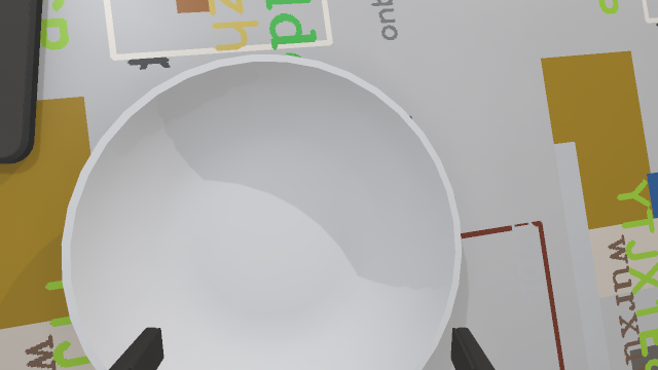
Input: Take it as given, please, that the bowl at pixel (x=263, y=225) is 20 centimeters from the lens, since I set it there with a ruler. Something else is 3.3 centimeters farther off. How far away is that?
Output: Going by the figure you gave, it's 23.3 centimeters.
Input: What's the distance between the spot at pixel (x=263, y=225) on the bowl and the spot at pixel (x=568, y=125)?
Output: 17 centimeters
